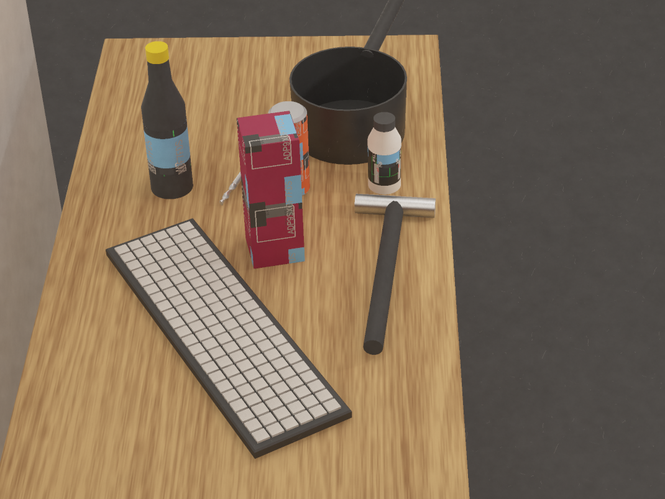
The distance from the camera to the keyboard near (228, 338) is 193 cm.
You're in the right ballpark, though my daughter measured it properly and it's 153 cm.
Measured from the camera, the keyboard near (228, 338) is 153 cm away.
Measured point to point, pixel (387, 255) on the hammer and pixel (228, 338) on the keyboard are 20 cm apart.
